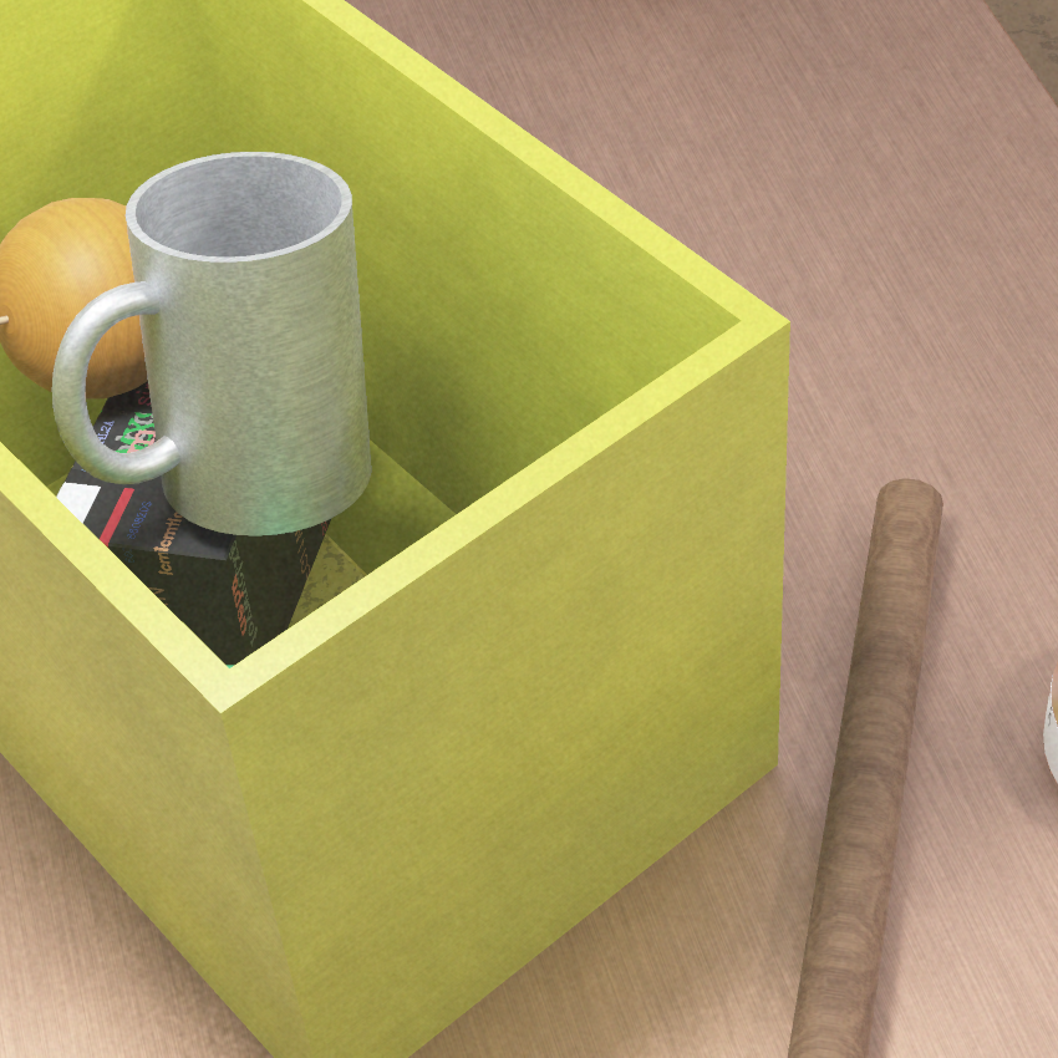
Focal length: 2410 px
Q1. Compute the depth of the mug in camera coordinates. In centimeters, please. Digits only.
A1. 72.8

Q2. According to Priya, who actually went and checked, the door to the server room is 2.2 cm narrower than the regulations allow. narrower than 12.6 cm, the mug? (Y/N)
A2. Y

